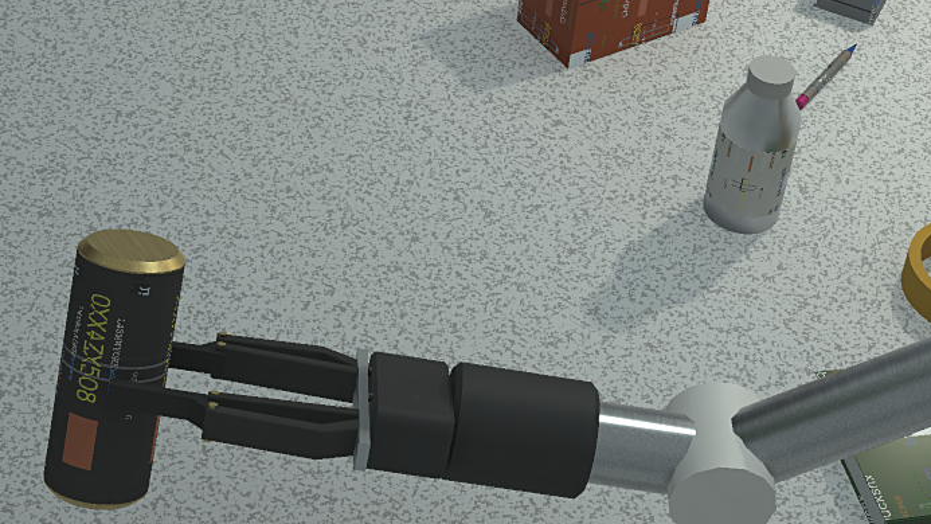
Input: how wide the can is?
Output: 5.2 cm
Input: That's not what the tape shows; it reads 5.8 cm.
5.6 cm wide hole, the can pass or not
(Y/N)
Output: N
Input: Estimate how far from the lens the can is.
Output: 125.4 cm
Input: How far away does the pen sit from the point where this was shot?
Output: 185.6 cm
